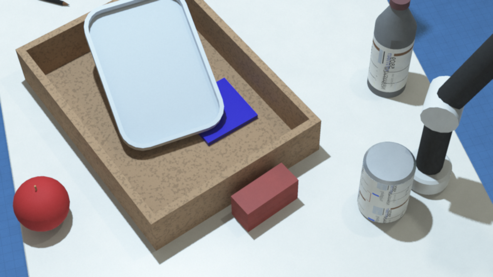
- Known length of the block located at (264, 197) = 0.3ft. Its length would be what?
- 0.3ft
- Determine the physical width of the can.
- 0.2ft
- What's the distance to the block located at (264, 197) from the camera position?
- 3.8ft
